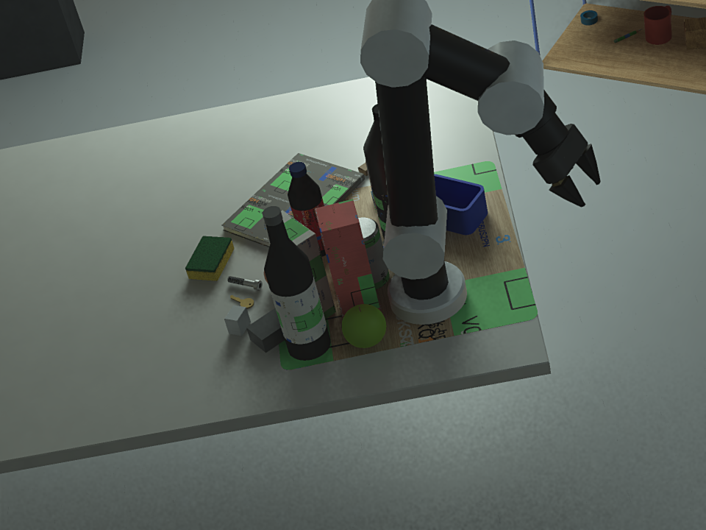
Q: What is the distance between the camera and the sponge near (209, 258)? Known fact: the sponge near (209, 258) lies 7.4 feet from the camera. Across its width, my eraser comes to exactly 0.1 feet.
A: 7.4 feet
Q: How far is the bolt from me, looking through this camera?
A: 7.3 feet
